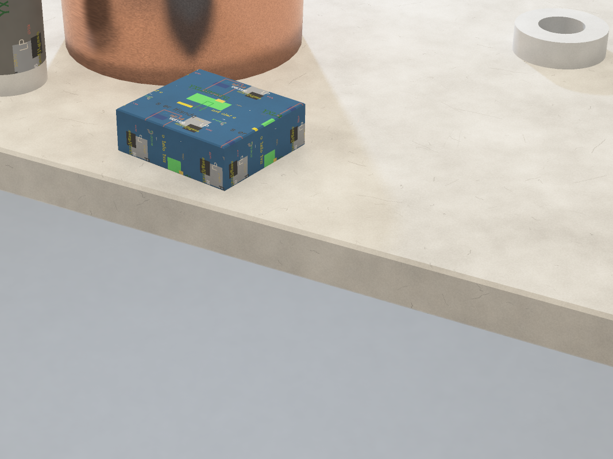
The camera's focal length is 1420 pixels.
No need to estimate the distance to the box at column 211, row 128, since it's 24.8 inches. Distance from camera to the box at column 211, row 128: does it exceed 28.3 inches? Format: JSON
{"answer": false}
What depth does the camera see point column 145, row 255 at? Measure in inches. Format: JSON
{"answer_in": 71.3}
